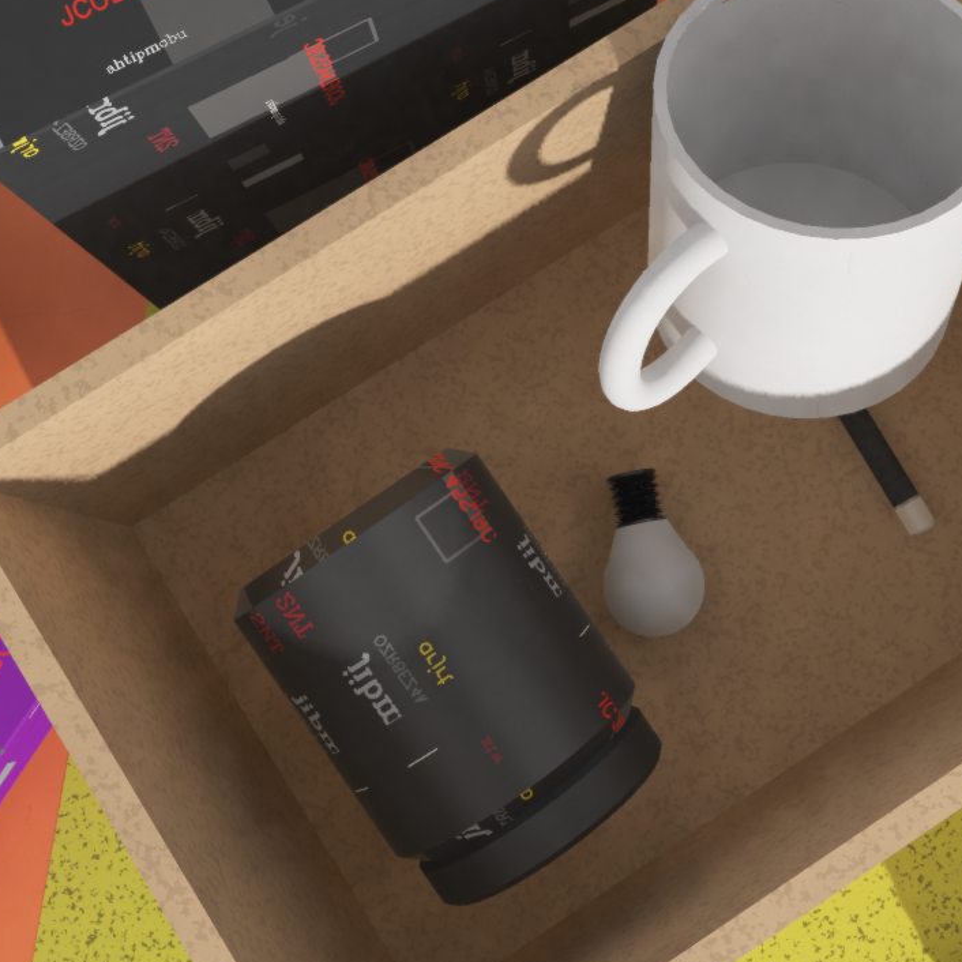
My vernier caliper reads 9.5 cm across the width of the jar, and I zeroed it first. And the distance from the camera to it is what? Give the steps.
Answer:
Actual size ≈ 9.5 cm (your figure)
Edge pixels: (335, 766), (577, 600)
Size in pixels = √((577 - 335)² + (766 - 600)²) = 293 px
Focal length ≈ 1710 px
Depth = focal length · actual size / size in pixels = 1710 · 9.5 / 293 = 55.4 cm
